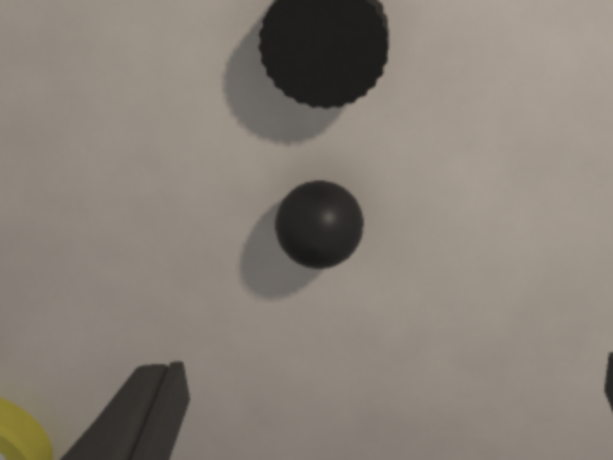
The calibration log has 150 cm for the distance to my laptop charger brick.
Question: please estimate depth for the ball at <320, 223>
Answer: 32 cm.

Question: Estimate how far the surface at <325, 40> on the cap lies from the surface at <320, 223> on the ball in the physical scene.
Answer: 8.2 cm.

